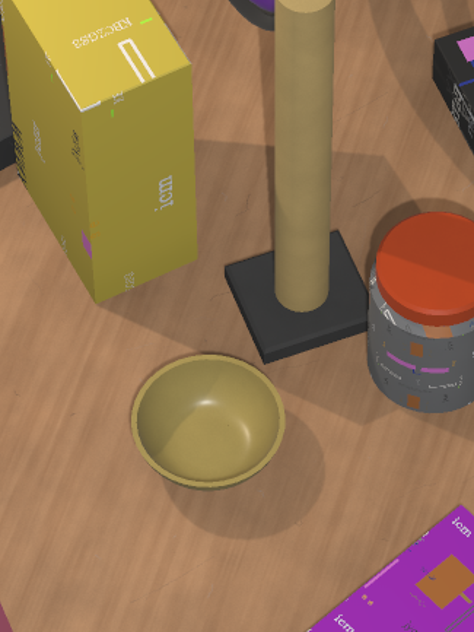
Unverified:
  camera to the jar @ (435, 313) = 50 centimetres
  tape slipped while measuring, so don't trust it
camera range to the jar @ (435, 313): 191 centimetres.
